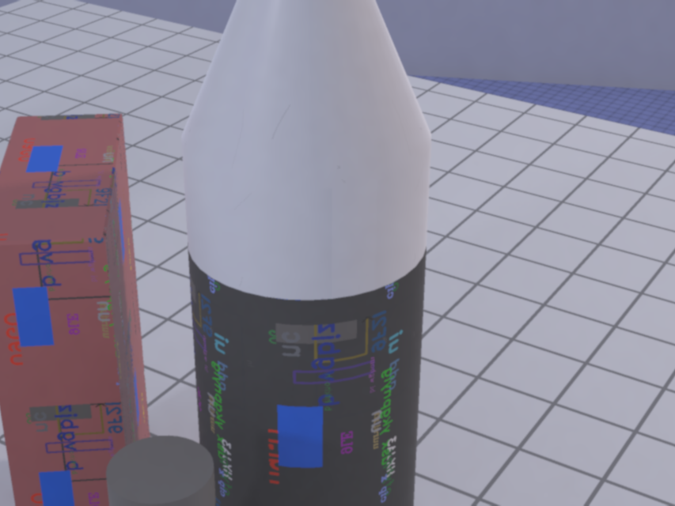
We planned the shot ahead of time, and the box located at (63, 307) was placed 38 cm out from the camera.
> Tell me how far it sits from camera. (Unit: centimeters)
38 cm from the camera.
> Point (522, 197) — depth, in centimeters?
It's 75.9 cm away.
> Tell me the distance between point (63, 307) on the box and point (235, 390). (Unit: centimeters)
Straight line: 6 cm.
